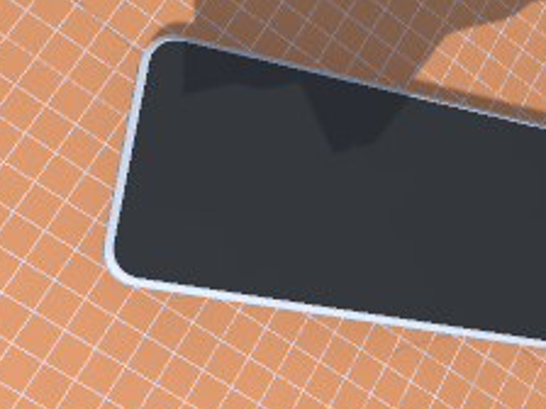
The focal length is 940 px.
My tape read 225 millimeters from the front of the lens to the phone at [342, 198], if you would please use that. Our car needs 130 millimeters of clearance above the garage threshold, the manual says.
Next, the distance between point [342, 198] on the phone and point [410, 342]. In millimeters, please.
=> 41 mm
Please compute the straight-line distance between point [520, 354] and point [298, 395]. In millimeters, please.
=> 61 mm
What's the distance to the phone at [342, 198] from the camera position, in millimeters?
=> 225 mm
